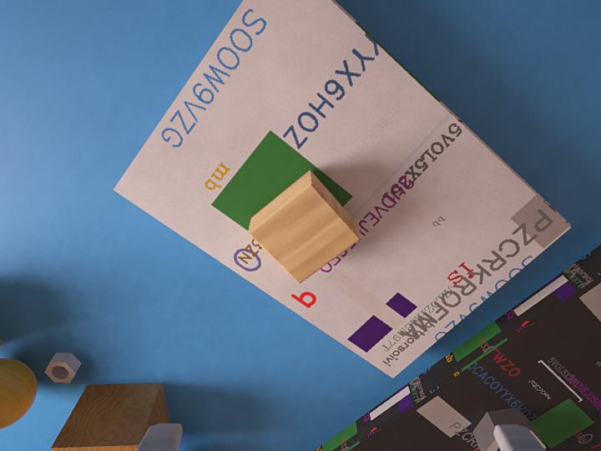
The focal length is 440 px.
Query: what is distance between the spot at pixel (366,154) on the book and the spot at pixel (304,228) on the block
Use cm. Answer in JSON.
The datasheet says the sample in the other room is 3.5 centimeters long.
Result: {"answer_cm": 4.5}
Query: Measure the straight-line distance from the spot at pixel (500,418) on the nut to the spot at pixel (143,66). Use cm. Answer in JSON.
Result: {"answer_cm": 27.7}
